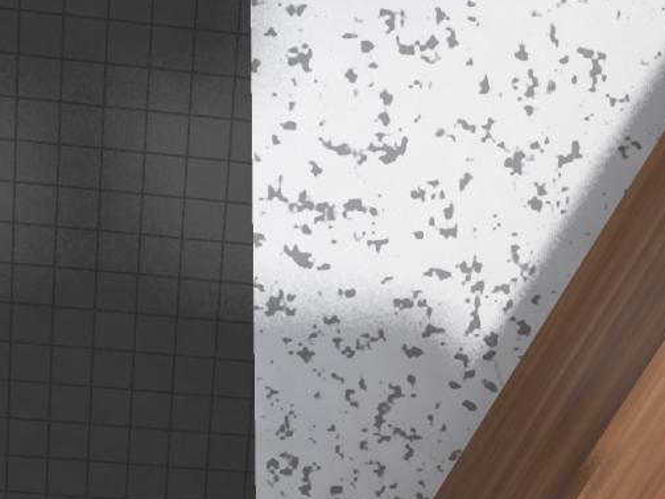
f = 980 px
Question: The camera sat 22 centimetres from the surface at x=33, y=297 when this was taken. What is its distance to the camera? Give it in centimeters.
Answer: 22 centimetres.

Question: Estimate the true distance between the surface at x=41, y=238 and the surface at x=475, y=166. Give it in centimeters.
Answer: Roughly 9.6 centimetres.

